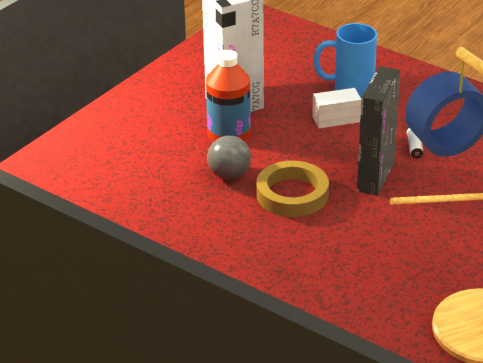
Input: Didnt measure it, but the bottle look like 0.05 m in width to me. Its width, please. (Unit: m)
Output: Roughly 0.07 m.
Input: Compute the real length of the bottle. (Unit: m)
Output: Roughly 0.14 m.
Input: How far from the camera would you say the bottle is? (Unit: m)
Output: Roughly 2.02 m.
